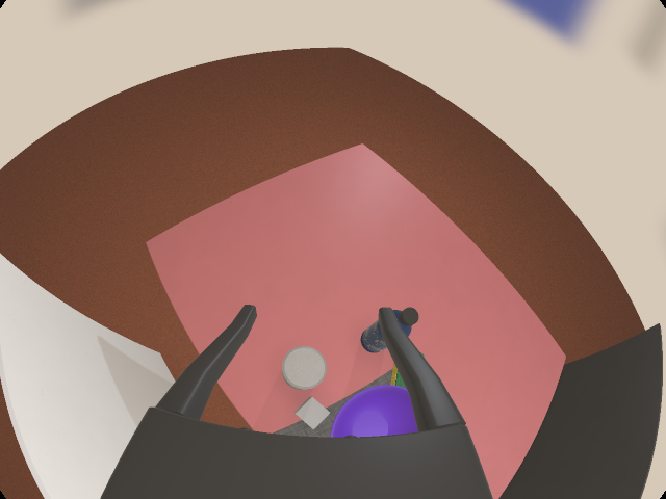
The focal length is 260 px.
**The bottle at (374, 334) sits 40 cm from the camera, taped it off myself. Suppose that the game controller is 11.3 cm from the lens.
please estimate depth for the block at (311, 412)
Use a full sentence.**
Along the camera's viewing axis, the block at (311, 412) is 34.5 cm out.

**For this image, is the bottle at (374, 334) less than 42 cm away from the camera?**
Yes

